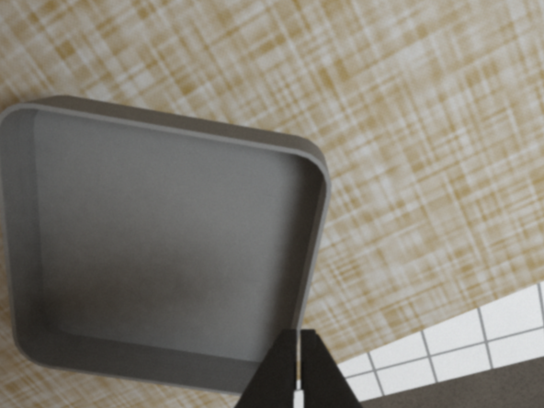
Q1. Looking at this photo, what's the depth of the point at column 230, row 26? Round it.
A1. 20 centimeters

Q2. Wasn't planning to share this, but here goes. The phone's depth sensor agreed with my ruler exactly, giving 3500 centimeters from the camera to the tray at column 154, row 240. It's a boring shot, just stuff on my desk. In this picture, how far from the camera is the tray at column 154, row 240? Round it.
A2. About 24 centimeters, going by the photo. Is 3500 centimeters a typo?

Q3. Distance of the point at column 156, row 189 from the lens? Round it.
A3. 23 centimeters

